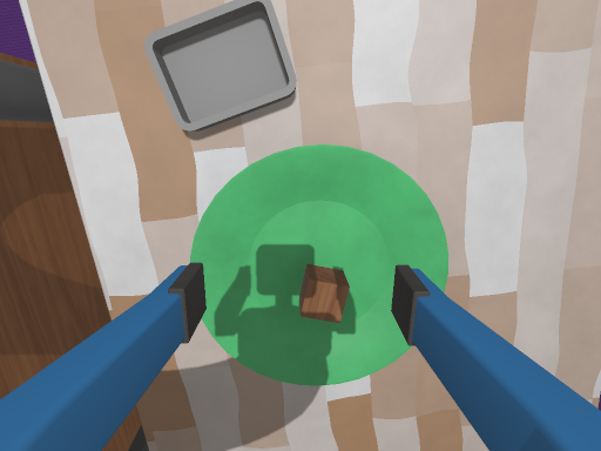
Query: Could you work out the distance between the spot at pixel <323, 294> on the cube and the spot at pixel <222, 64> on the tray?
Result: 212 mm
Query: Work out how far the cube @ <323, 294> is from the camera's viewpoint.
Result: 293 mm
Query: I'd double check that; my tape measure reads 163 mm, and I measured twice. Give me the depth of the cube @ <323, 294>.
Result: 163 mm
